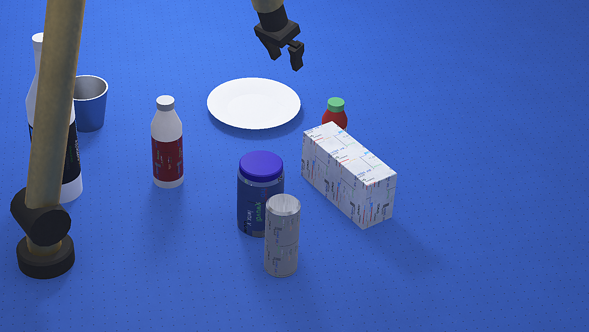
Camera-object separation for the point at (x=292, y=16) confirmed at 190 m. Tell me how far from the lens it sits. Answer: About 2.29 m, going by the photo. Is 190 m a typo?
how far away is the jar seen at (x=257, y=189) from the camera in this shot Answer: 1.61 m.
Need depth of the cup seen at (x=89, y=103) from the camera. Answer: 1.85 m.
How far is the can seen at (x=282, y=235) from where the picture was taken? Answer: 1.55 m.
